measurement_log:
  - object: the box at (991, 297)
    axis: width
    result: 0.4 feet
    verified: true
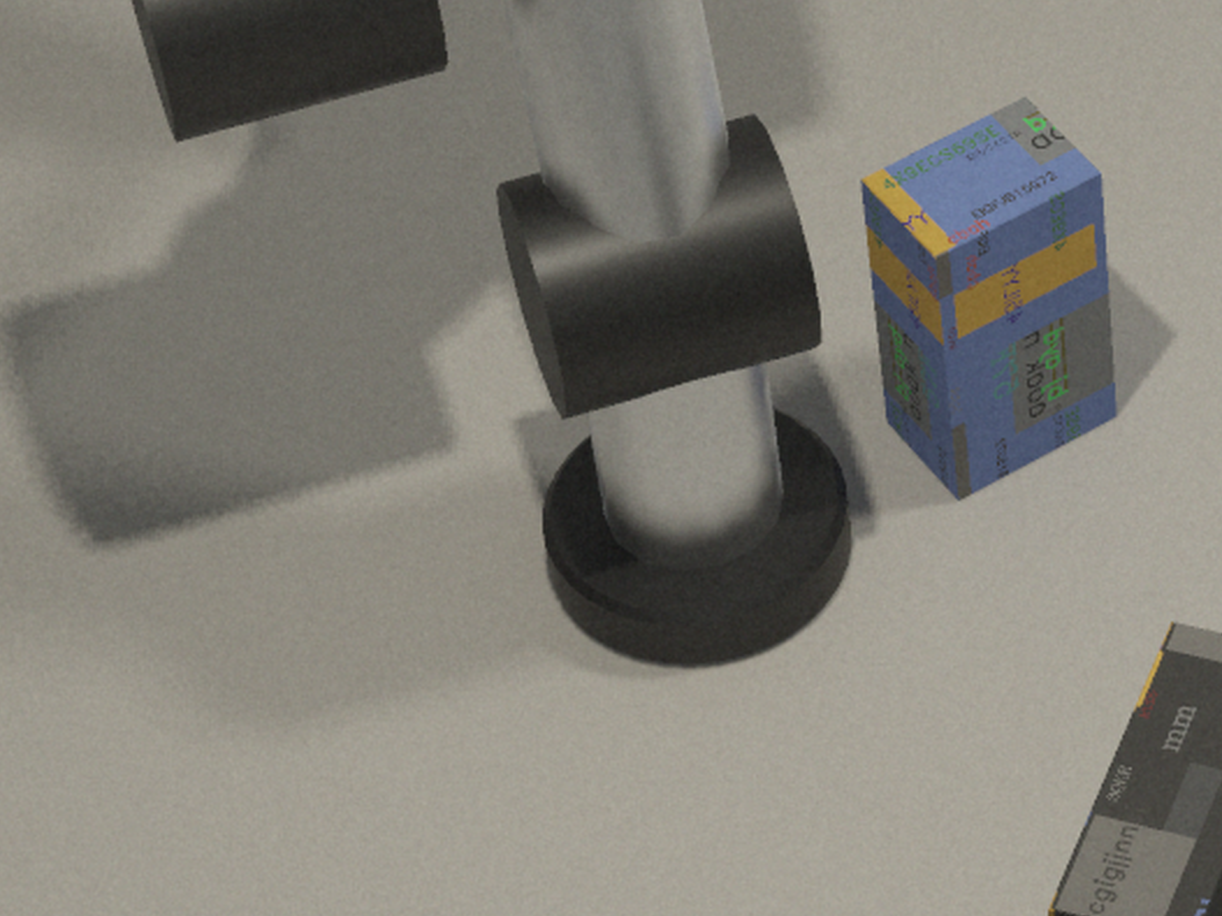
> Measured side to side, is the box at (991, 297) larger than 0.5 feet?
no
